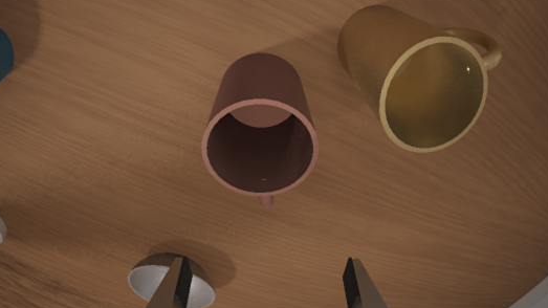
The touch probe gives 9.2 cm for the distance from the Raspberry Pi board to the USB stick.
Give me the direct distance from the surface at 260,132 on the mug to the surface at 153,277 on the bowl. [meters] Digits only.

0.277

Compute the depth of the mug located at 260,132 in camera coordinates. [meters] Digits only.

0.257

